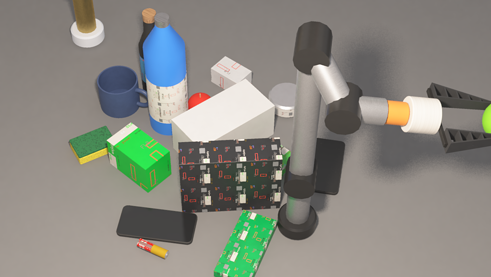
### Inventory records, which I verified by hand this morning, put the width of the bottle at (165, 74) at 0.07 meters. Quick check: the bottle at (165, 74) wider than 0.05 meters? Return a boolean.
True

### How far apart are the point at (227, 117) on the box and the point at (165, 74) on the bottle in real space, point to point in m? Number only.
0.13

